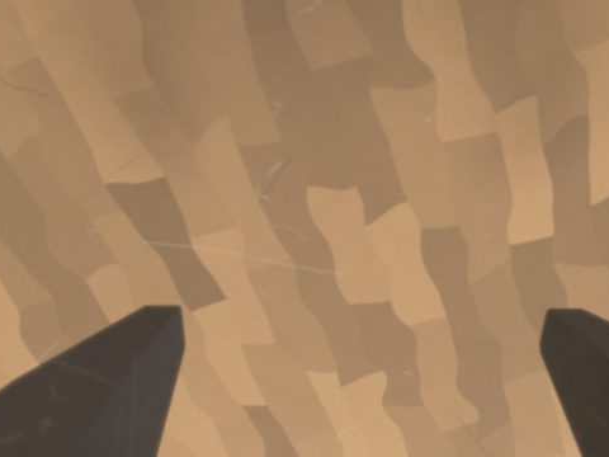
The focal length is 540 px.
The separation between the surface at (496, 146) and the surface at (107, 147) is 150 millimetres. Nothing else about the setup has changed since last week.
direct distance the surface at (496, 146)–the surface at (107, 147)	150 millimetres
